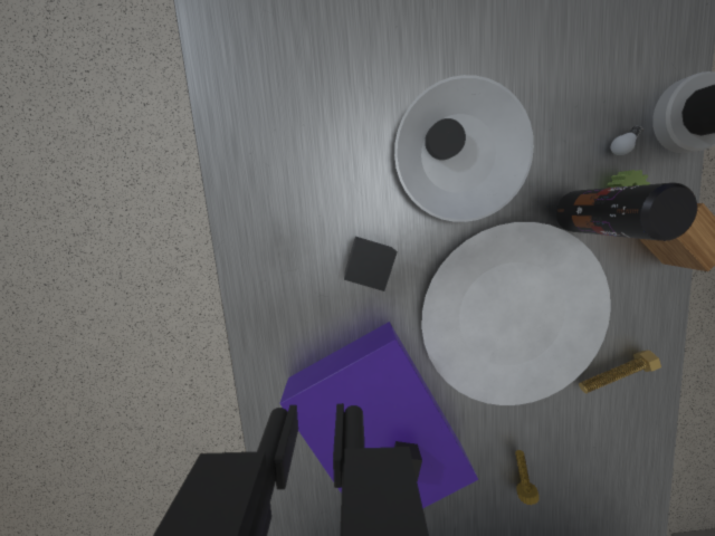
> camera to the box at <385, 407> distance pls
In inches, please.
Roughly 15.9 in from the viewpoint.
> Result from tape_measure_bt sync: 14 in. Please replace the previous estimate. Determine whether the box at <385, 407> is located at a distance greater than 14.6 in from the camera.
no
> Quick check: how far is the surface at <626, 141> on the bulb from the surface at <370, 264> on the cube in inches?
I get 11.8 in.
